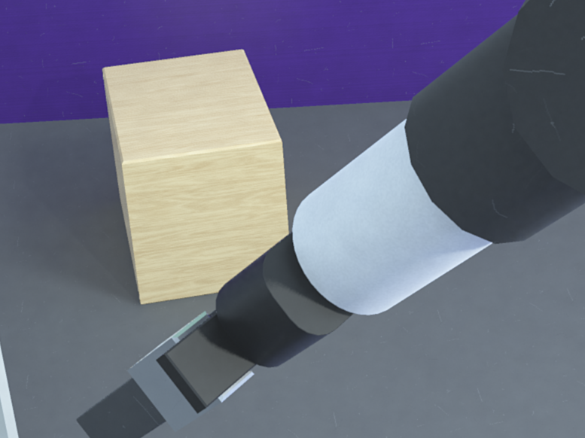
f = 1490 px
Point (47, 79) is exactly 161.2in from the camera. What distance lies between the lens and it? That's 161.2in.
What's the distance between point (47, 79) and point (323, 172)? 33.4in
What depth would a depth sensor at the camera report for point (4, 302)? The depth is 132.1in.
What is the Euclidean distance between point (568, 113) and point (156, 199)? 111.3in
